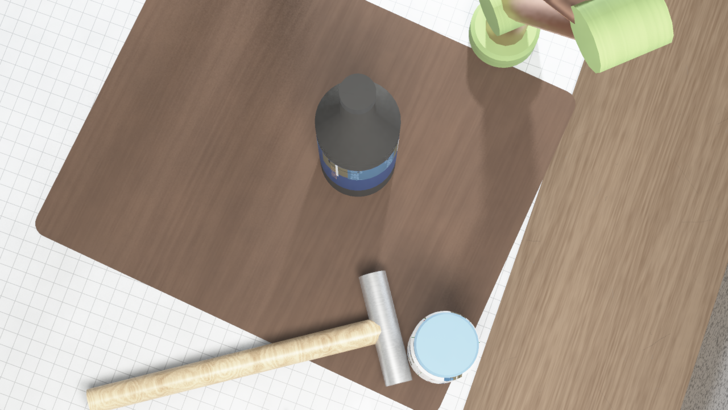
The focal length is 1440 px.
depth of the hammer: 1.4 meters.
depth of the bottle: 1.23 meters.
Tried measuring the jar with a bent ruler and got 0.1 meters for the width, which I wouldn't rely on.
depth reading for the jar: 1.31 meters.
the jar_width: 0.07 meters.
